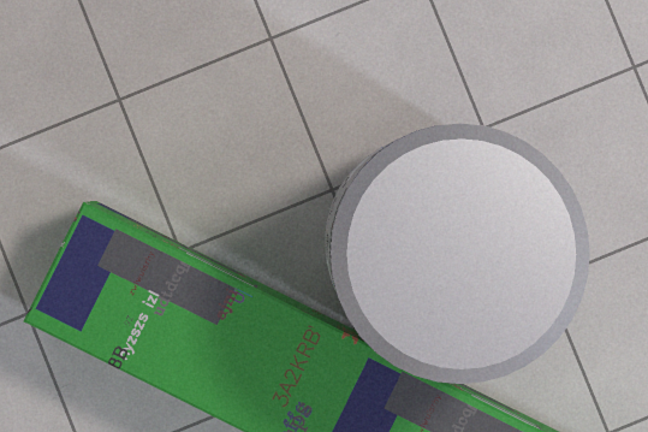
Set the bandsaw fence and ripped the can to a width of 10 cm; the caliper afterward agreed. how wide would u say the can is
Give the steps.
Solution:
True span ≈ 10.0 cm, as given
Answer: 10.0 cm
